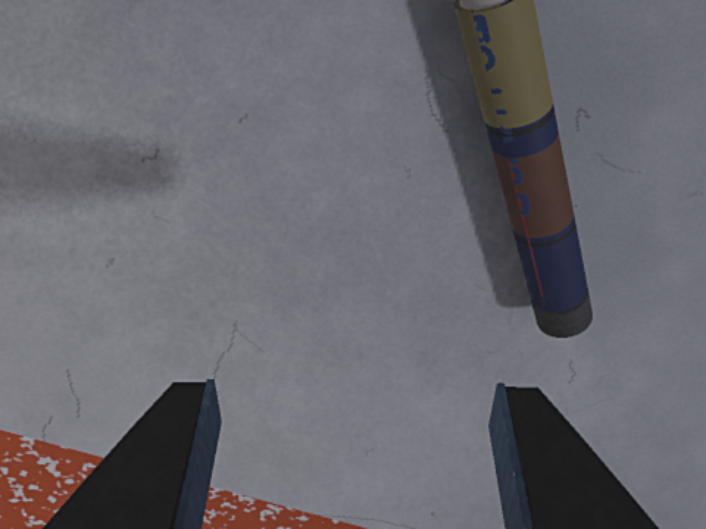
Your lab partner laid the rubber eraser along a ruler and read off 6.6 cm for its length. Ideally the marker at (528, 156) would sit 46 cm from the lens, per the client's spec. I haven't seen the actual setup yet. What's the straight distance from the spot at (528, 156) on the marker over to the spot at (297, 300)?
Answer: roughly 6.7 cm
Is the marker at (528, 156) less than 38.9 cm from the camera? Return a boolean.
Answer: true
